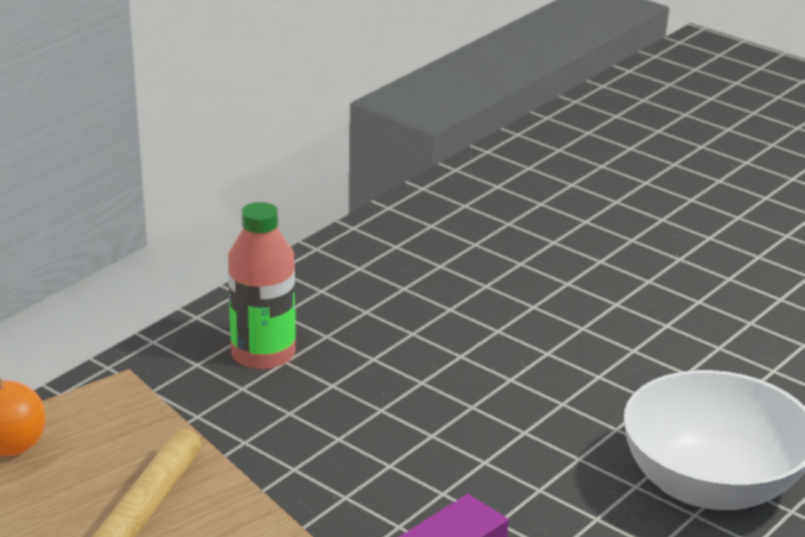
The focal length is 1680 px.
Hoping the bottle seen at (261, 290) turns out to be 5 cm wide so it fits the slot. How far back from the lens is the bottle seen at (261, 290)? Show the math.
True size ≈ 5.3 cm
Opposite edges: (229, 285), (293, 284)
Size in pixels = sqrt((293 - 229)^2 + (285 - 284)^2) = 64 px
Distance from the camera = focal length * true size / size in pixels = 1680 * 5.3 / 64 = 139.1 cm
